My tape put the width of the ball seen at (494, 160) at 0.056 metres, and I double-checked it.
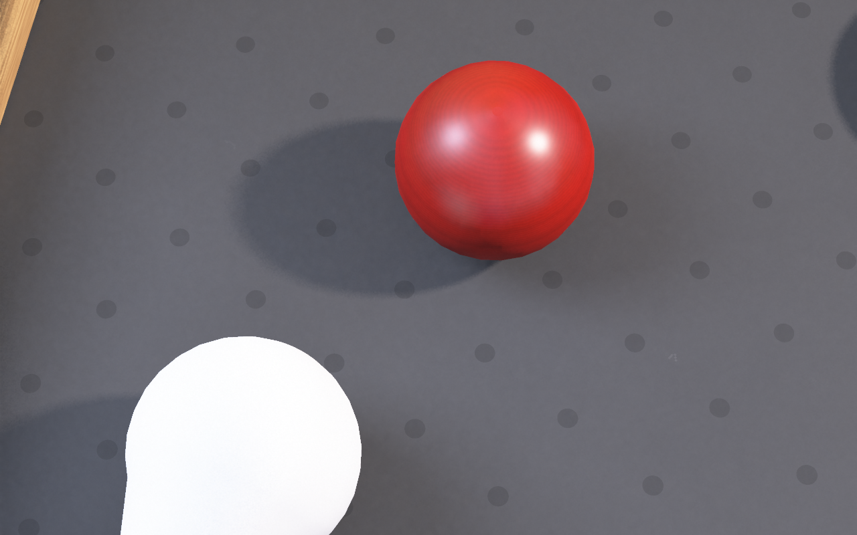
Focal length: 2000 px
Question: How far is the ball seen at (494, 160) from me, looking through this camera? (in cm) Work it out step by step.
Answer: Actual span ≈ 5.6 cm (your figure)
Edges: (395, 160), (594, 160)
Span in the image = 594 − 395 = 199 px
Distance = focal length × actual span ÷ span in the image = 2000 × 5.6 ÷ 199 = 56.3 cm
